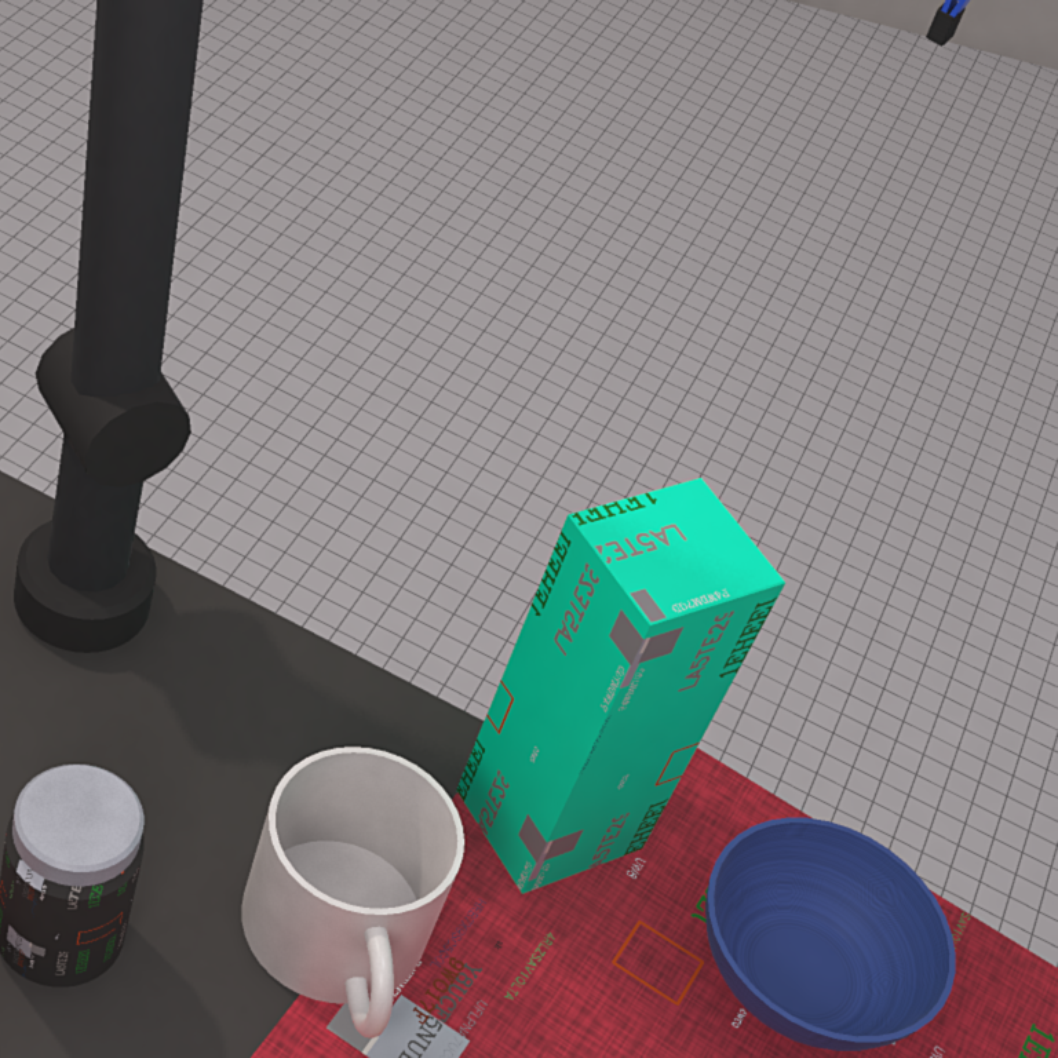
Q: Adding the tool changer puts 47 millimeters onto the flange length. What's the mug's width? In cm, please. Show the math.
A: Distance from the camera ≈ 90.3 cm
Edge pixels: (259, 844), (435, 920)
Size in pixels = sqrt((435 - 259)^2 + (920 - 844)^2) = 192 px
Focal length ≈ 2010 px
True size = distance from the camera * size in pixels / focal length = 90.3 * 192 / 2010 = 8.6 cm
